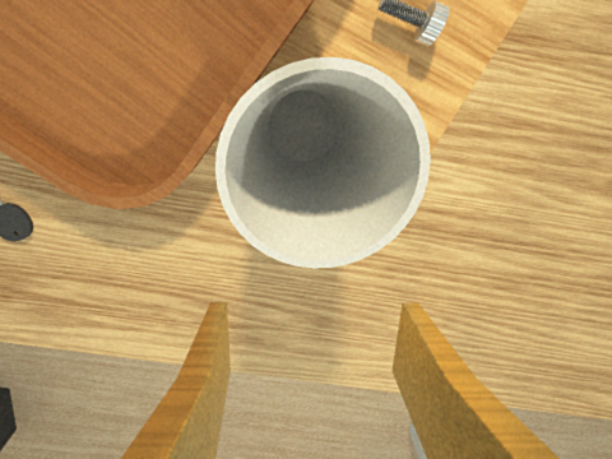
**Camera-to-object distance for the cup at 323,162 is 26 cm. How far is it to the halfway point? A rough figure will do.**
Going by the figure you gave, it's 13 cm.

